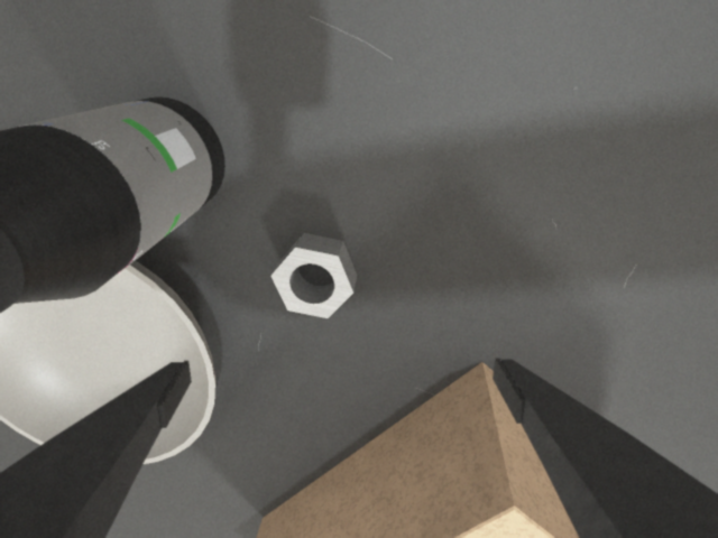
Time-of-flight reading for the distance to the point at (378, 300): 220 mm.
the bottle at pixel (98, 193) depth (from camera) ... 120 mm
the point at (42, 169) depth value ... 112 mm
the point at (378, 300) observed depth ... 220 mm
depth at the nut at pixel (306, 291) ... 212 mm
